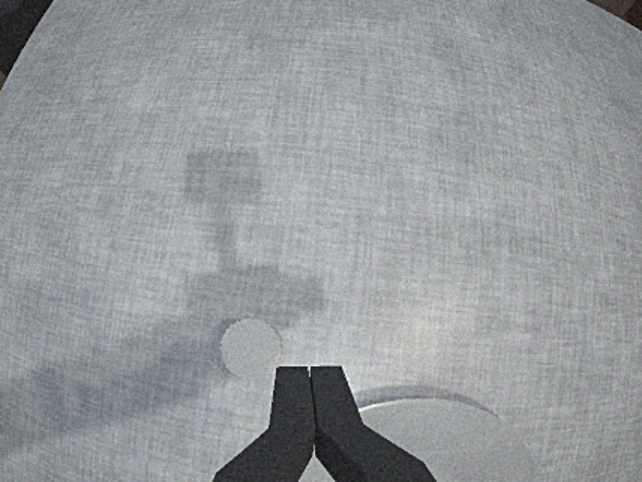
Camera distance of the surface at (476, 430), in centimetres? roughly 21.9 cm
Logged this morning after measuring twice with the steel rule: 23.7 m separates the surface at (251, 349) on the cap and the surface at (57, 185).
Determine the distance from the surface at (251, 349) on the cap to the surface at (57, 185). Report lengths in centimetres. Roughly 23.7 cm. The 23.7 m figure must have the wrong number or unit.
